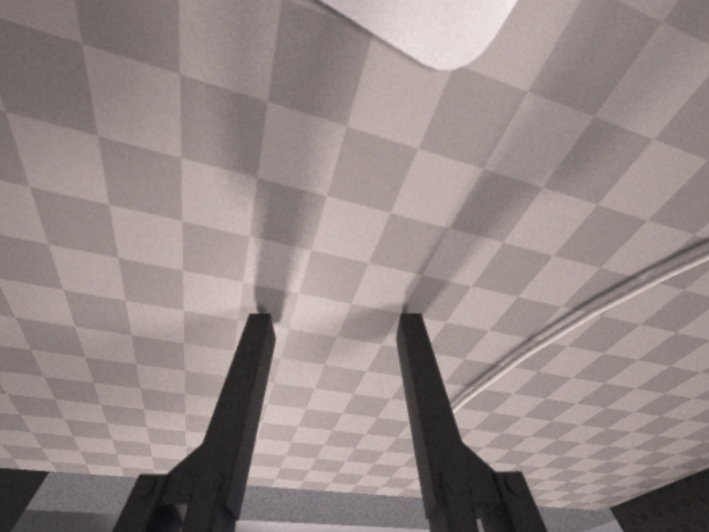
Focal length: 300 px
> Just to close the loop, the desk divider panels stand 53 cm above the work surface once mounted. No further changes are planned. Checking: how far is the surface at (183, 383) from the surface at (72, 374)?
Around 5.3 cm, point to point.
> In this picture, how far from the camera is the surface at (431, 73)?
8 cm.
